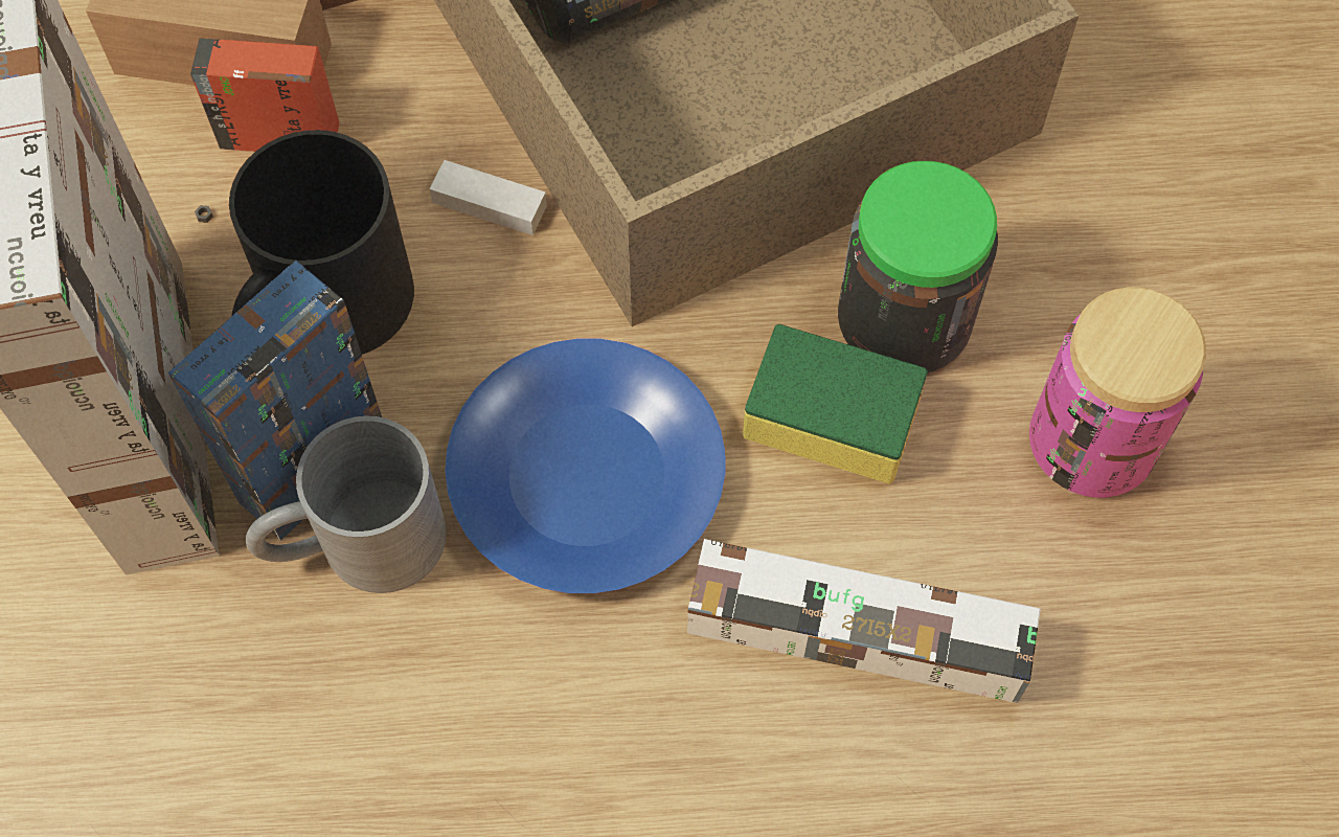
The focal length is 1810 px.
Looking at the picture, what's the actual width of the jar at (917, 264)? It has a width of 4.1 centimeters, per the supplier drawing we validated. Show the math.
Physical span ≈ 4.1 cm, as given
Answer: 4.1 cm
